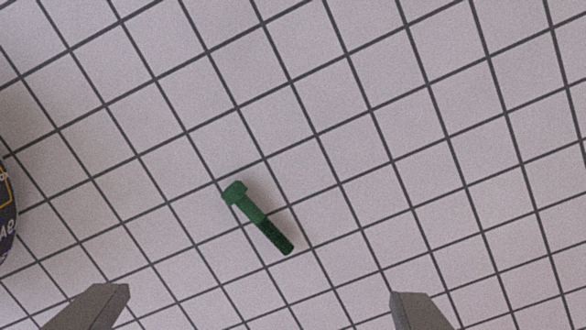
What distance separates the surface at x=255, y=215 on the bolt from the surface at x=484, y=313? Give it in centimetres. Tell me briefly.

Around 9 cm, point to point.

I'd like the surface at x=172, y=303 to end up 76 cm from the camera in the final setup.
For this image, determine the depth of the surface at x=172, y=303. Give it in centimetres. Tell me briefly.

That's 15 cm.

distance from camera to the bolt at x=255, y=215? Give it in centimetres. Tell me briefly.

Estimated at 13 cm.

